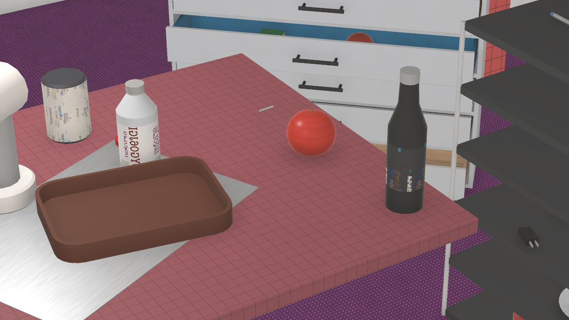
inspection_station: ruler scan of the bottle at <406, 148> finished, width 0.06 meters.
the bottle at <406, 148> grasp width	0.06 meters
